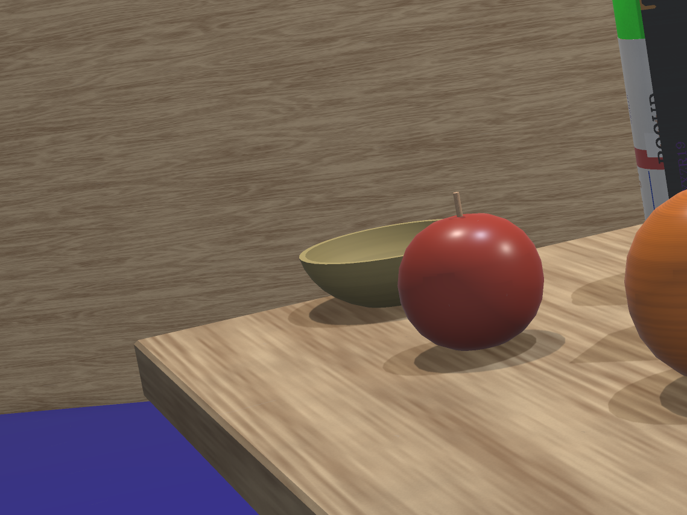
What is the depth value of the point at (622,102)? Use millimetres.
Roughly 4113 mm.
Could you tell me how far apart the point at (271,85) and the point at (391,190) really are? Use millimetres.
I'd say 337 mm.
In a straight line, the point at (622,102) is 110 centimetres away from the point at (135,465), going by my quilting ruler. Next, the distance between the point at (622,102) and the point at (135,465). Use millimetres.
1100 mm, as you mentioned.
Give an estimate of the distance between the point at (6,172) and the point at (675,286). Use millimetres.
It comes to 3613 mm.
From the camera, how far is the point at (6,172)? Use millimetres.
4174 mm from the camera.
